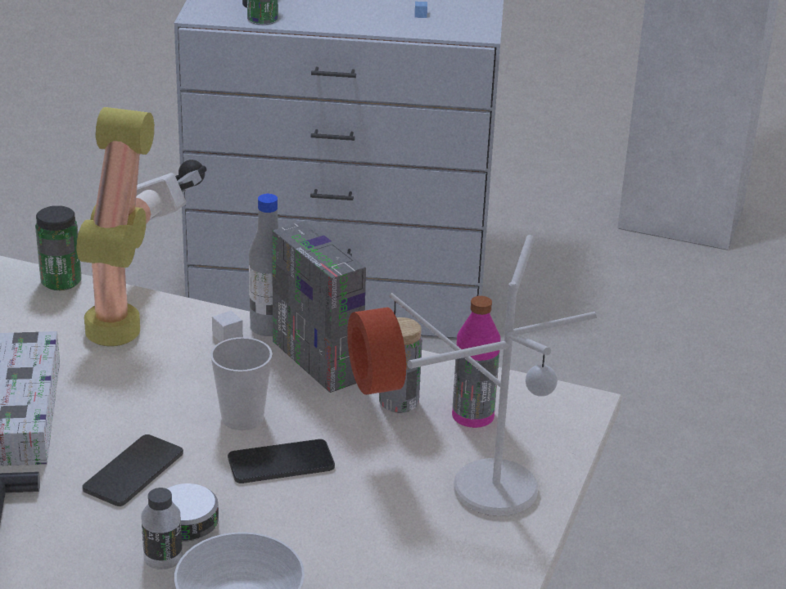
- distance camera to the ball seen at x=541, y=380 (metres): 1.96
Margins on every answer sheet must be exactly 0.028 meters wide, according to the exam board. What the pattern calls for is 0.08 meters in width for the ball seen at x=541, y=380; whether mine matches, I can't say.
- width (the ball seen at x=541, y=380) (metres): 0.04
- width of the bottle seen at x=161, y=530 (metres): 0.05
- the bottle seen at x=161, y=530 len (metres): 0.11
